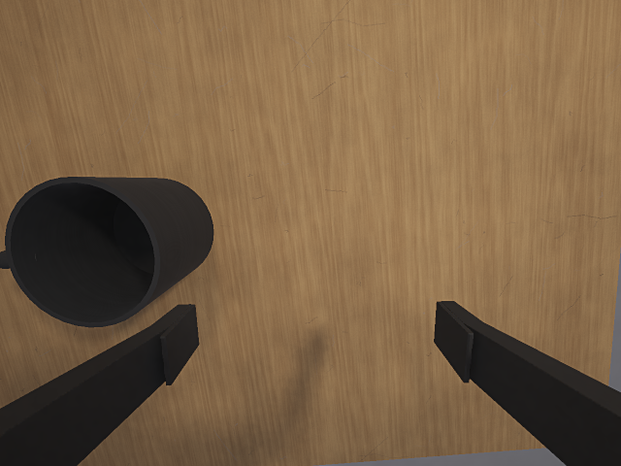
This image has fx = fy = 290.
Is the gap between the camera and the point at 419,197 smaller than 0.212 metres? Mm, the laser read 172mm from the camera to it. yes
